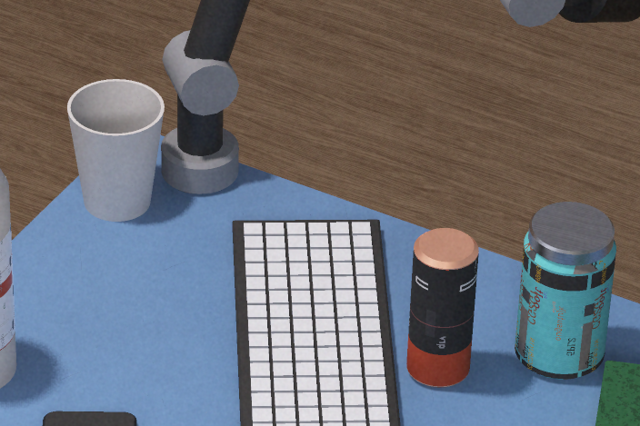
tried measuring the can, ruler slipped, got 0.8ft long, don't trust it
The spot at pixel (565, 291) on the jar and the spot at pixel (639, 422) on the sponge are 0.4ft apart.
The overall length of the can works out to 0.5ft.
